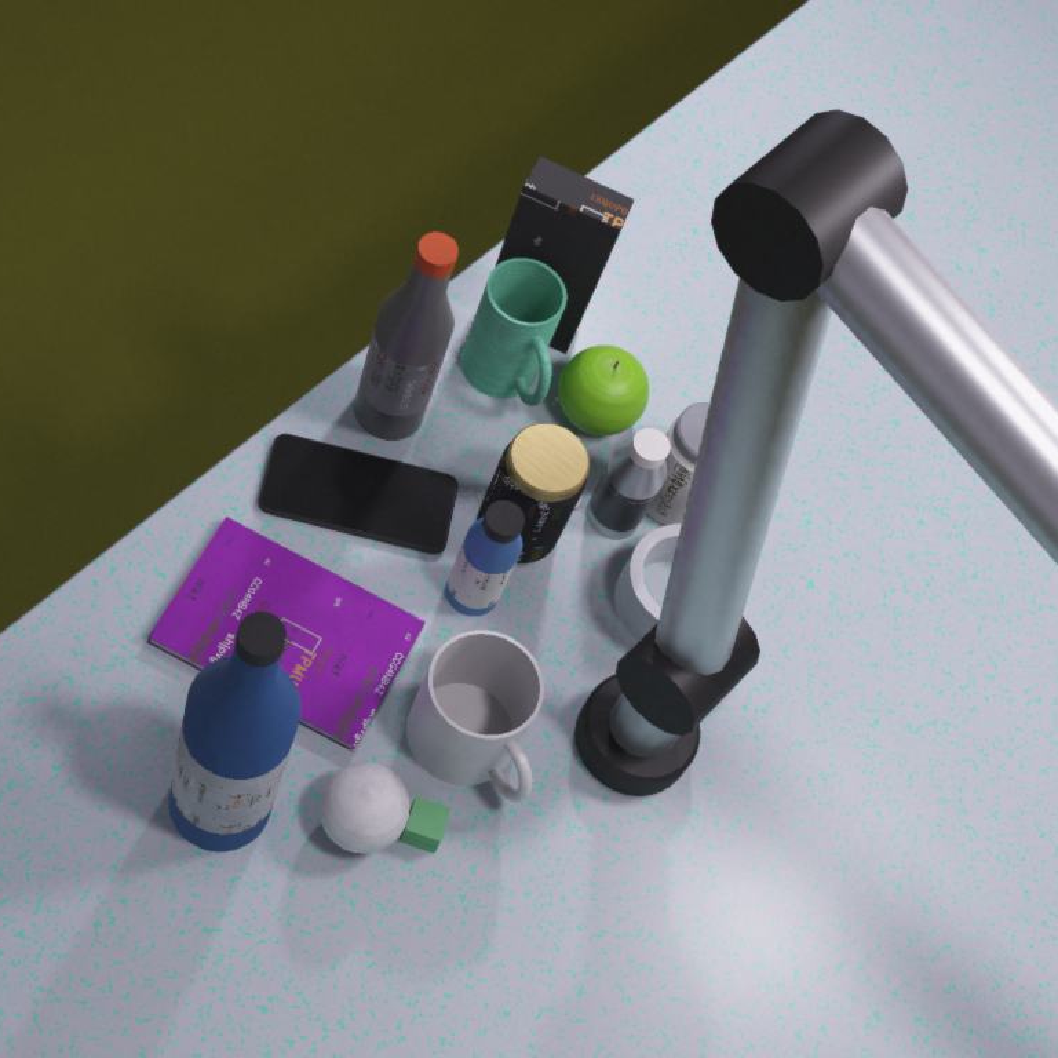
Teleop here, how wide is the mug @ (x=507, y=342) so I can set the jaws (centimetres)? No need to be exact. 6 centimeters
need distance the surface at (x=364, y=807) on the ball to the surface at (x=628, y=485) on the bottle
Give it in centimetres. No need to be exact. 34 centimeters
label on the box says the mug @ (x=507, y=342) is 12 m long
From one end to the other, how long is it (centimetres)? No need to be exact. It looks closer to 12 centimeters, so I'd double-check that 12 m.
